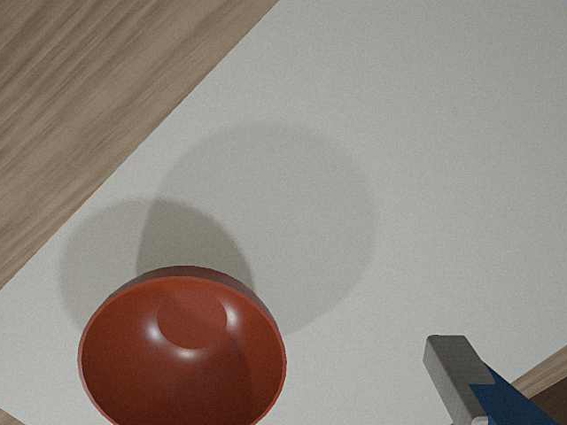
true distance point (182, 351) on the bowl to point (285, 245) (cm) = 13.7
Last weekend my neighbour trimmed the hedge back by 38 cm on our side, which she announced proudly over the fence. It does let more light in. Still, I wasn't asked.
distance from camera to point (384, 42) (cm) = 33.1
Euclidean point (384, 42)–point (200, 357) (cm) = 30.4
